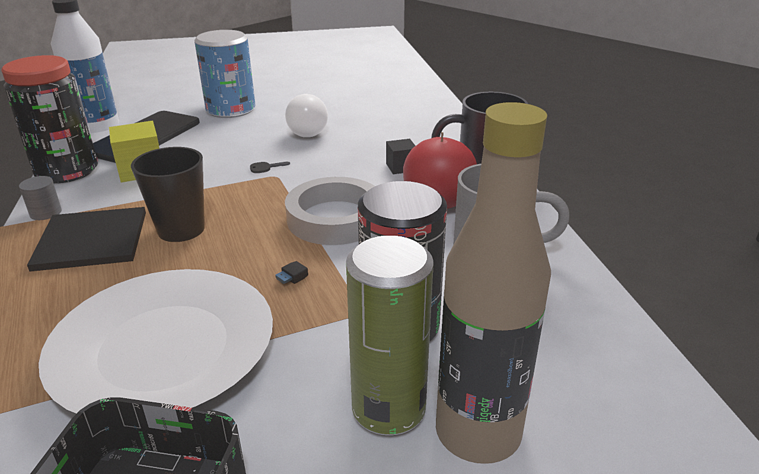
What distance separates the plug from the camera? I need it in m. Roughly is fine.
0.57 meters
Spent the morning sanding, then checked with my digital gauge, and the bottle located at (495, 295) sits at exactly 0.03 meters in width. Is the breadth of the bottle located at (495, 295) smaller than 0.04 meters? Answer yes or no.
Yes
